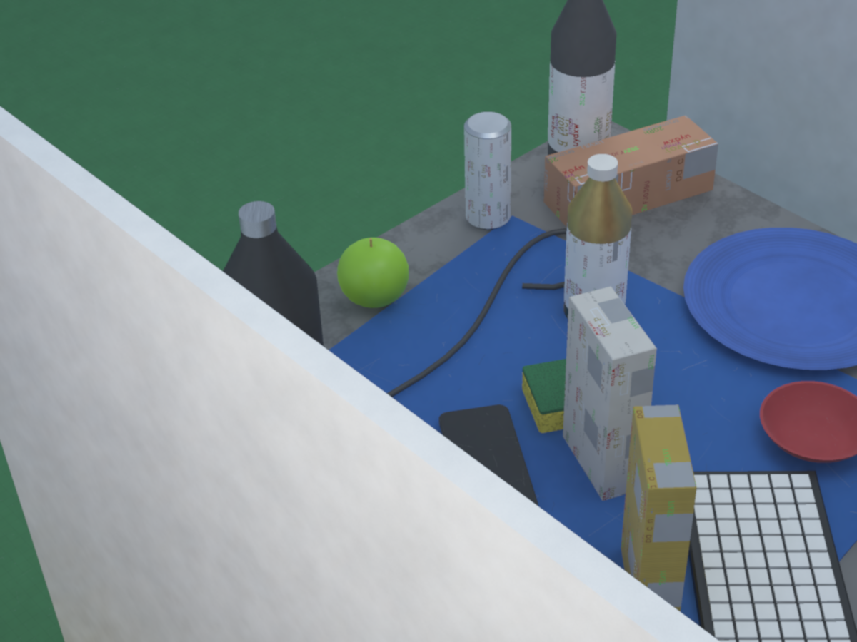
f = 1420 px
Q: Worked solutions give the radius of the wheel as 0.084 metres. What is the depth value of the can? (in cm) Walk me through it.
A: Real size ≈ 5.2 cm
Edge pixels: (465, 170), (510, 170)
Apparent size = 510 - 465 = 45 px
Distance = focal length · real size / apparent size = 1420 · 5.2 / 45 = 164.1 cm
